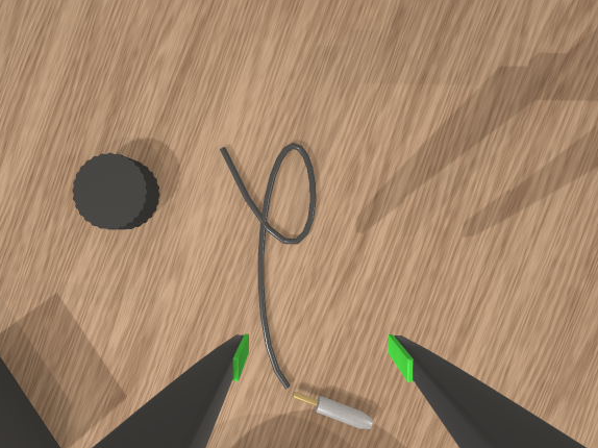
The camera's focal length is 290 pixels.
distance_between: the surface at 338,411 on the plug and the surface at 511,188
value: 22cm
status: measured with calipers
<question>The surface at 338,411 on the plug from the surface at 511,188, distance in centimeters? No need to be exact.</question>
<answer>22cm</answer>
